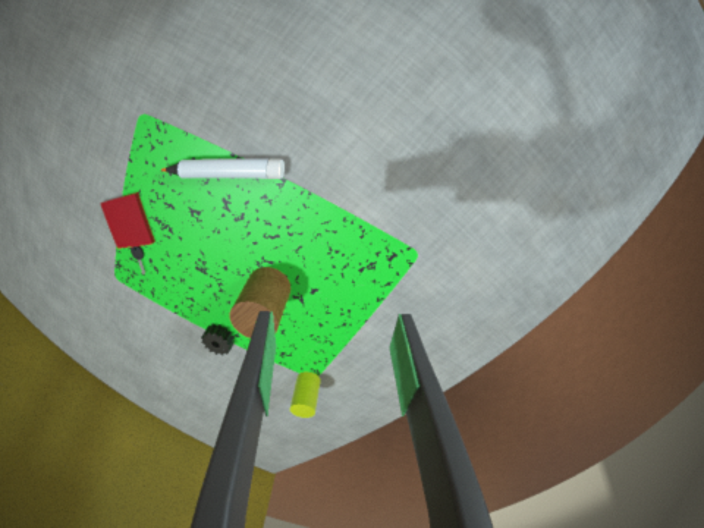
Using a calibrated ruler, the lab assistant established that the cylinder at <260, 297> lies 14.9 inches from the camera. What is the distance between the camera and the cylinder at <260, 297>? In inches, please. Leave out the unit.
14.9
